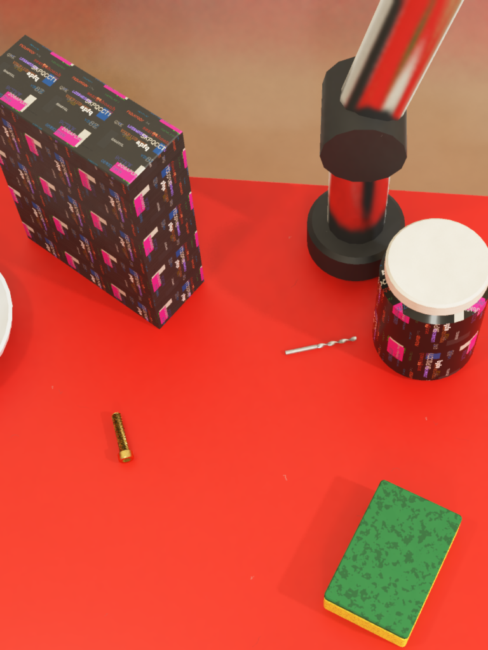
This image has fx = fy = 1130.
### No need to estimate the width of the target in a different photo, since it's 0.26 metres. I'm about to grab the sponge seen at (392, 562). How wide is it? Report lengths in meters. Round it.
0.07 metres.

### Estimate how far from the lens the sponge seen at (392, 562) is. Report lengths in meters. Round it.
0.81 metres.

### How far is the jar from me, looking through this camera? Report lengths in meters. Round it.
0.81 metres.

